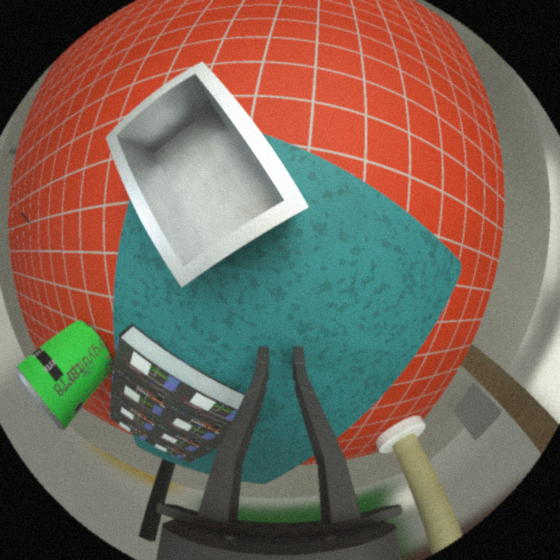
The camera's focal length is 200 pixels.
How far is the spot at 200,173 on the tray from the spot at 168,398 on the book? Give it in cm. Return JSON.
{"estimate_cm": 18.8}

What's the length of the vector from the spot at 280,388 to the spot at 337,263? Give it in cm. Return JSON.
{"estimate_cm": 12.3}

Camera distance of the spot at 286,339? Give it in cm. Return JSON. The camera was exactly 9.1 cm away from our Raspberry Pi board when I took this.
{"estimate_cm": 14.6}

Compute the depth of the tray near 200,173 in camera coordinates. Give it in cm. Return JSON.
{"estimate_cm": 10.7}

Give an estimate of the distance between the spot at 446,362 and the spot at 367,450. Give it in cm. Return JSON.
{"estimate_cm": 21.6}

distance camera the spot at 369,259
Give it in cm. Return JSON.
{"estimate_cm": 13.1}

